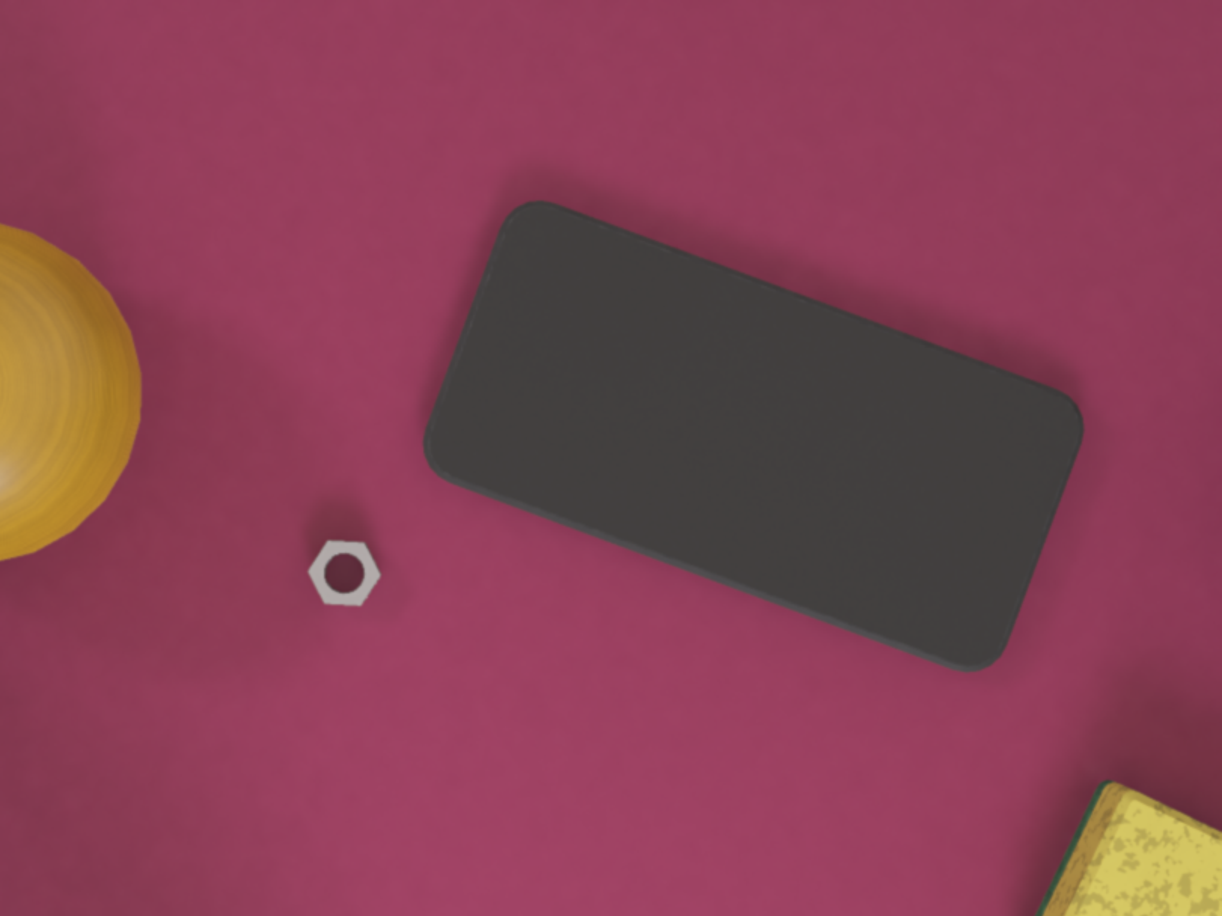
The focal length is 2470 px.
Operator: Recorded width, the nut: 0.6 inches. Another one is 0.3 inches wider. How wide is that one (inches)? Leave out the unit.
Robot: 0.9
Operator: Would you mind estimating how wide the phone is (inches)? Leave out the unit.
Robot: 2.5
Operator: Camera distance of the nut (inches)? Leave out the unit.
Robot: 20.9
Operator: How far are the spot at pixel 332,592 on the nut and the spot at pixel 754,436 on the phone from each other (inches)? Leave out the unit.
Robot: 3.8
